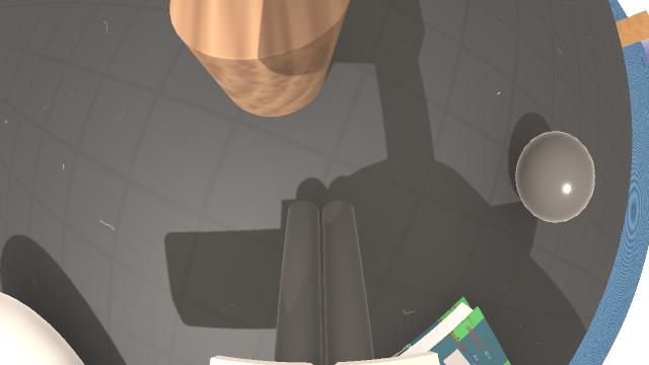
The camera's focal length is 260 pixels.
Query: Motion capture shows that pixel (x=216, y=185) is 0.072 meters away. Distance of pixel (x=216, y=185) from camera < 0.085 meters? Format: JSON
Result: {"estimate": true}
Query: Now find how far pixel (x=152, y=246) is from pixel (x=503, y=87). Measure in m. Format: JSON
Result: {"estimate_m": 0.145}
